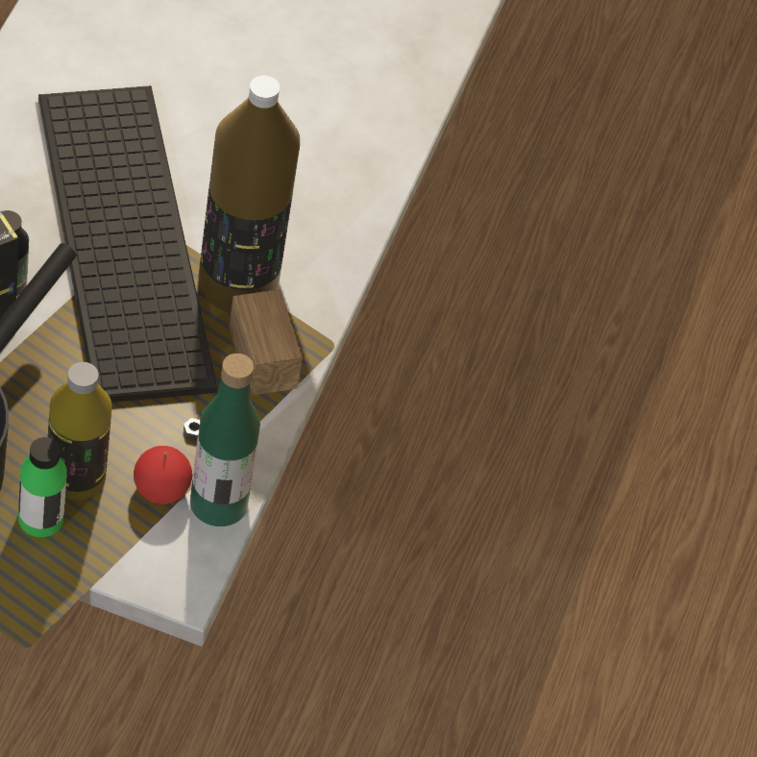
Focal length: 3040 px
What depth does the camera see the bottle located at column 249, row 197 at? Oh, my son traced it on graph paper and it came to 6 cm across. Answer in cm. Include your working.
Actual size: about 6.0 cm (your figure)
Endpoints: (208, 188), (291, 200)
Apparent size = sqrt((291 - 208)^2 + (200 - 188)^2) = 84 px
Depth = focal length * actual size / apparent size = 3040 * 6.0 / 84 = 217.1 cm
